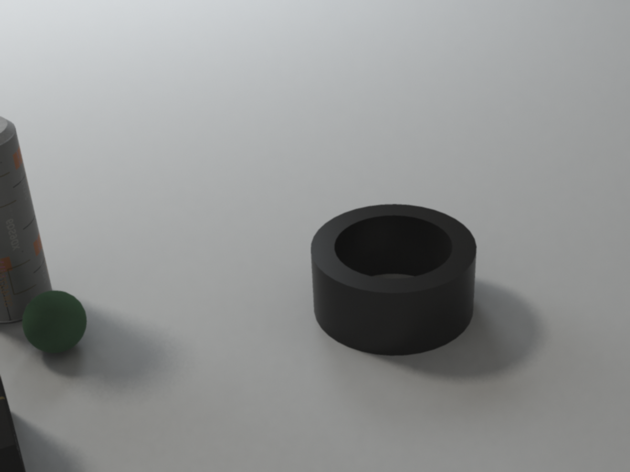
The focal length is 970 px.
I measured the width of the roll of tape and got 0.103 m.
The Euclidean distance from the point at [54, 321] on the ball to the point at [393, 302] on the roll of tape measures 0.21 m.
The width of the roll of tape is 0.103 m.
